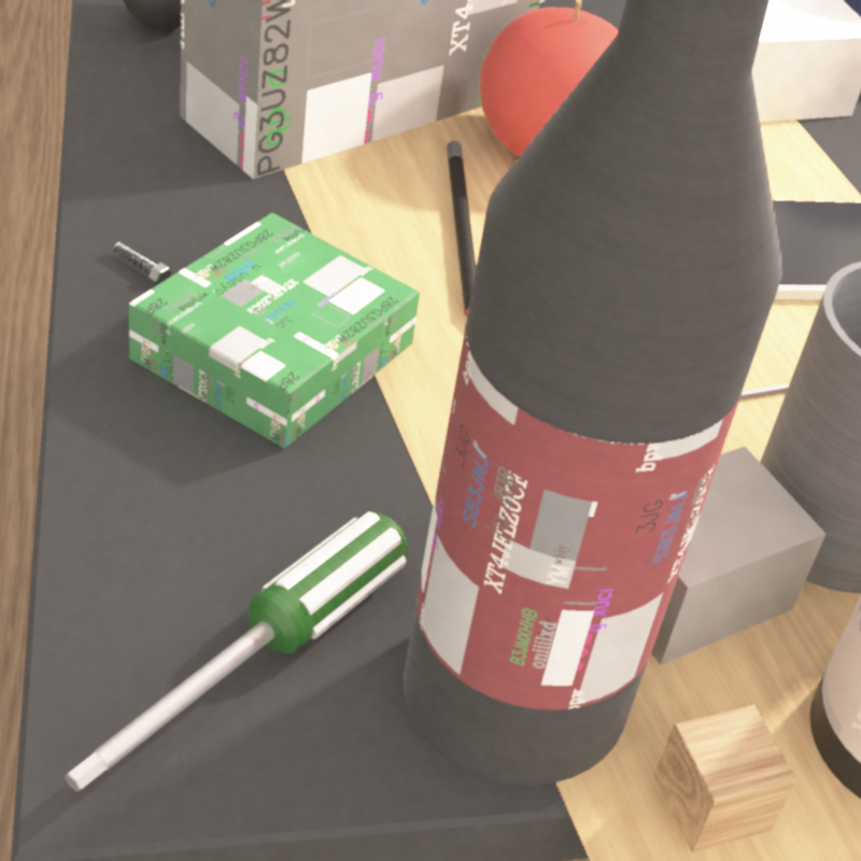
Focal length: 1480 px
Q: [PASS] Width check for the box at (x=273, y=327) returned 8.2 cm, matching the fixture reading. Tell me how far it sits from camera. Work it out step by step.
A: True size ≈ 8.2 cm (as stated)
Endpoints: (181, 270), (368, 379)
Size in pixels = √((368 − 181)² + (379 − 270)²) = 216 px
Distance = focal length × true size / size in pixels = 1480 × 8.2 / 216 = 56.2 cm
